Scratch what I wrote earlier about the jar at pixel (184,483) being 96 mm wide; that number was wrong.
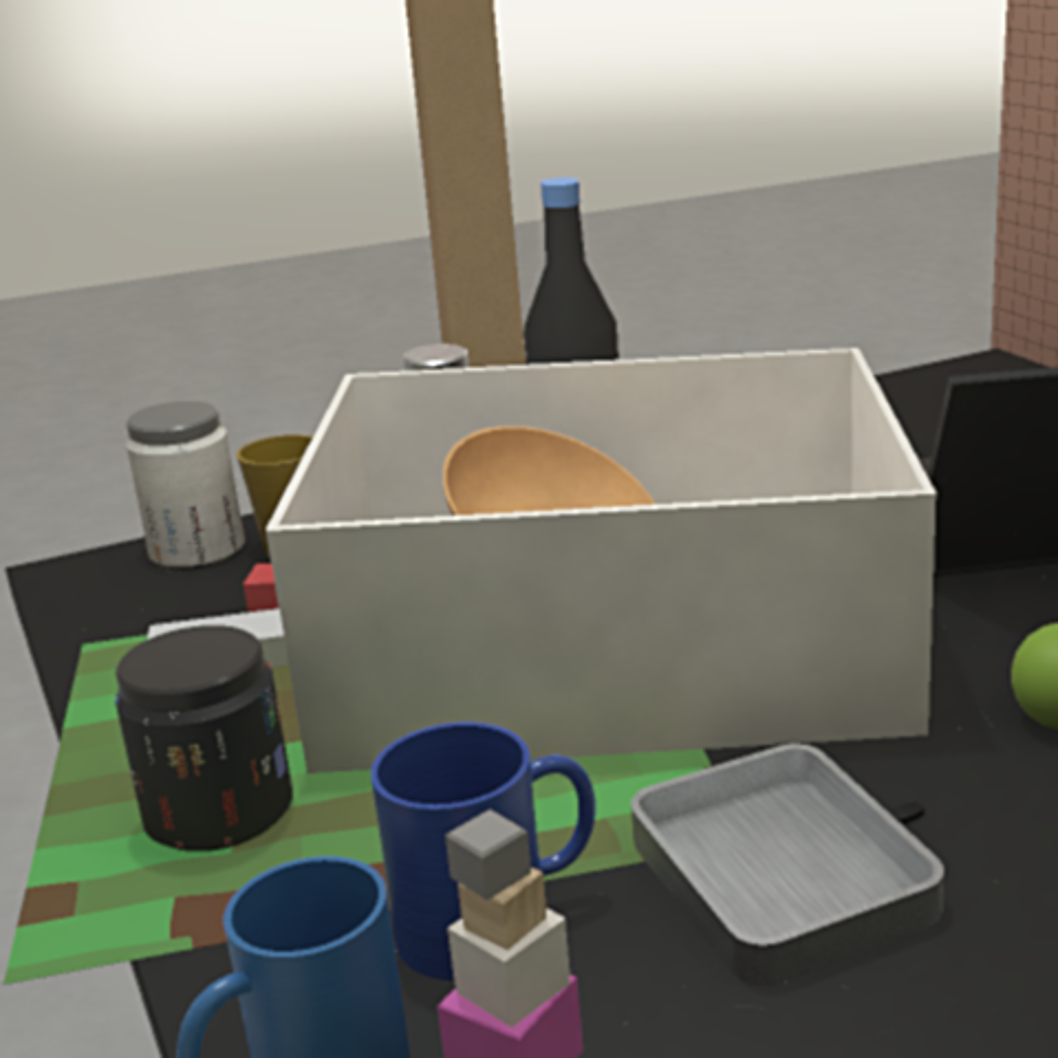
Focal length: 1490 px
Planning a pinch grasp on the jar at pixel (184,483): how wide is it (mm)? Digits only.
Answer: 74
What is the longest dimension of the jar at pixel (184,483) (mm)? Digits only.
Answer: 134
